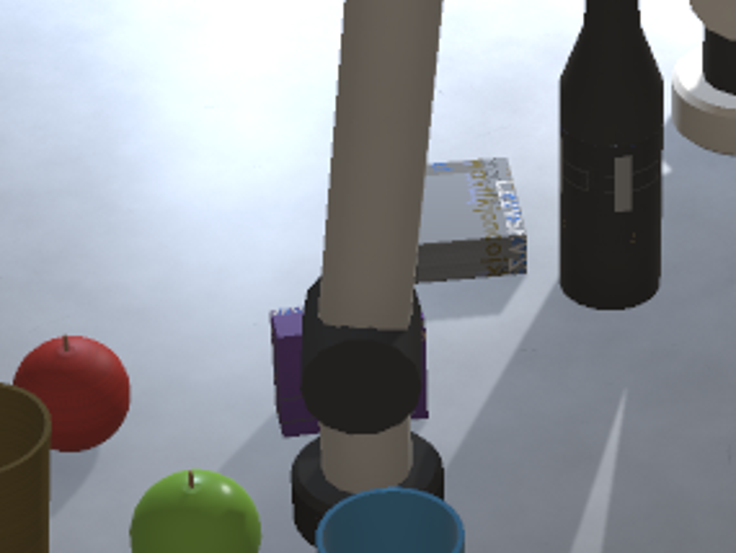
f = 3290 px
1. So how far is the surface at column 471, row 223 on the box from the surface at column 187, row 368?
0.19m
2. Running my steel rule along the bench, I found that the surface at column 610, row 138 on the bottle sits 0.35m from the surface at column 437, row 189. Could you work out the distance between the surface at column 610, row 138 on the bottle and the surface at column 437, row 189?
0.35m
